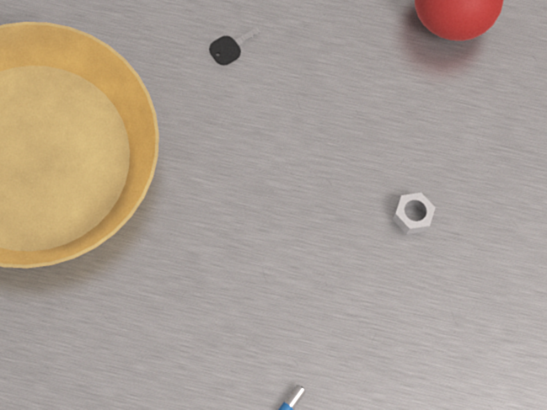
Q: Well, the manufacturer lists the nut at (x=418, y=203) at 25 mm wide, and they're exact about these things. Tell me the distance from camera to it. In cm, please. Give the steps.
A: Physical size ≈ 2.5 cm (from the question)
Endpoints: (396, 207), (431, 219)
Size in the image = √((431 - 396)² + (219 - 207)²) = 37 px
Focal length ≈ 1240 px
Depth = focal length × physical size / size in the image = 1240 × 2.5 / 37 = 83.8 cm
